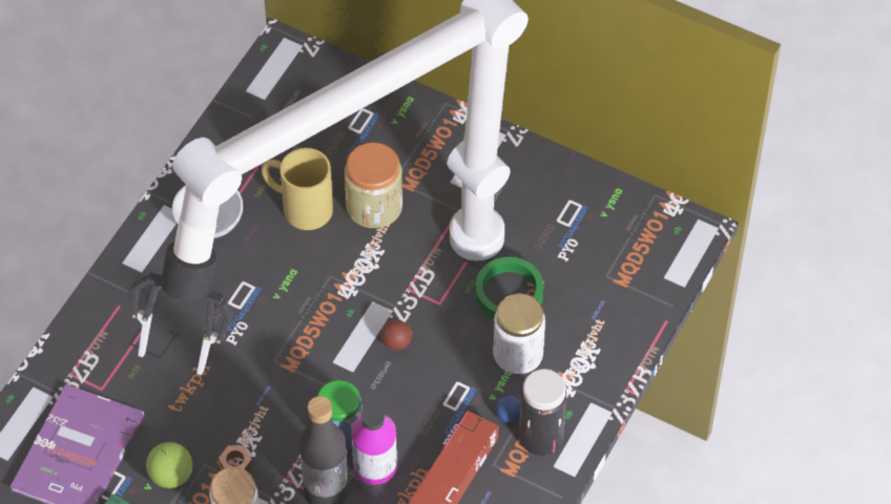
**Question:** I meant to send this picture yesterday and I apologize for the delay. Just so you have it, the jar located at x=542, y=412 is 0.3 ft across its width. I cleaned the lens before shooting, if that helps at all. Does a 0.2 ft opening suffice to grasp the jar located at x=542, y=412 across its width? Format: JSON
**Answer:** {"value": false}

